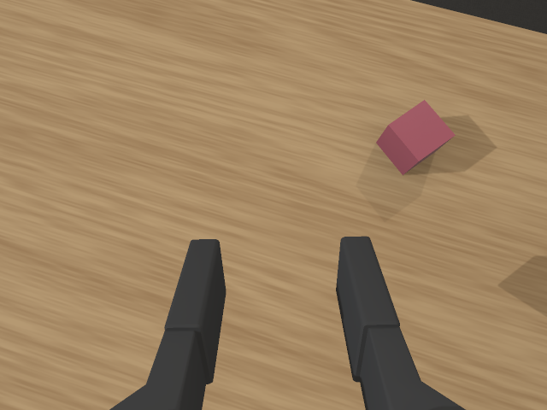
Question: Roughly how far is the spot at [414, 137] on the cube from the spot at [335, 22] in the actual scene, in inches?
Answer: The distance is about 4.5 in.

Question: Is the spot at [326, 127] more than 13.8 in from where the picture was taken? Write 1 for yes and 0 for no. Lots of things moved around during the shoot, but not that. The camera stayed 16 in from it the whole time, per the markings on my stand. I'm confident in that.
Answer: 1

